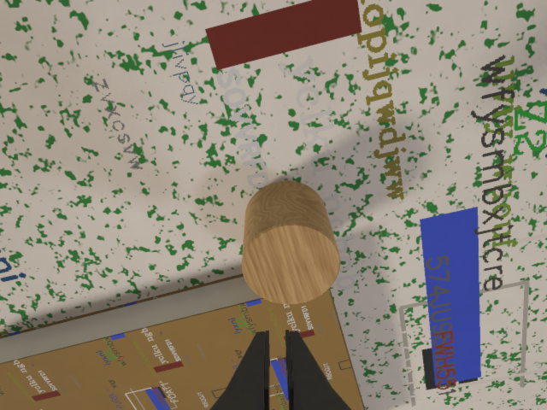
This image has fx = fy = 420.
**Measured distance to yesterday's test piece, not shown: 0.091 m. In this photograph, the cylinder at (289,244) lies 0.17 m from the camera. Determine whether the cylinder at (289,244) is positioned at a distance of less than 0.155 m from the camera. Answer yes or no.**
no

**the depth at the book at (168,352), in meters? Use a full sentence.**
Along the camera's viewing axis, the book at (168,352) is 0.22 m out.

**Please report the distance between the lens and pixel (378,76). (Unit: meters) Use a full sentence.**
The depth of pixel (378,76) is 0.182 m.

